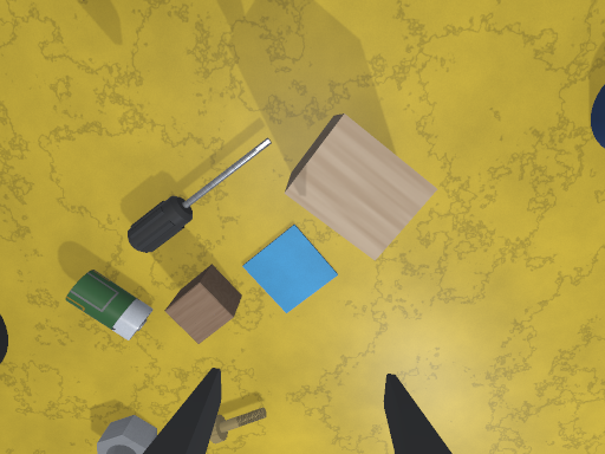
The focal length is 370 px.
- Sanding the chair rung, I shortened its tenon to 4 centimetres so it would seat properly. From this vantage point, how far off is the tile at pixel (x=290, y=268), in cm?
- approximately 26 centimetres
